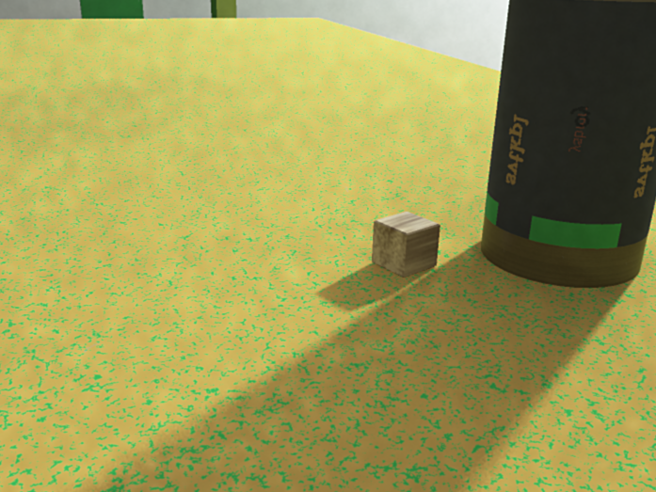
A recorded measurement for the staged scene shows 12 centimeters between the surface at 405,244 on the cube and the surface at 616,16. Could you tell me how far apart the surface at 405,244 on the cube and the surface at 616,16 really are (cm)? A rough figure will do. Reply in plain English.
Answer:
As the crow flies, the surface at 405,244 on the cube to the surface at 616,16 is 12 centimeters.
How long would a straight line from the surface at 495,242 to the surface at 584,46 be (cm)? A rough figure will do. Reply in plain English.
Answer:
Measured point to point, the surface at 495,242 and the surface at 584,46 are 9 centimeters apart.
